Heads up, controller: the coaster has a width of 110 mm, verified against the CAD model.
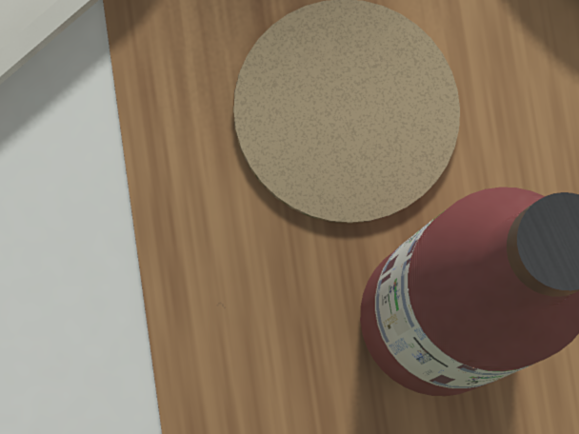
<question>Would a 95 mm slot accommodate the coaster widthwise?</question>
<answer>nope</answer>
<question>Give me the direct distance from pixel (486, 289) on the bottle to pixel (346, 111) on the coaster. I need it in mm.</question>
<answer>It comes to 247 mm.</answer>
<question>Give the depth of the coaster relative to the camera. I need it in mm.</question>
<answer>The depth is 1455 mm.</answer>
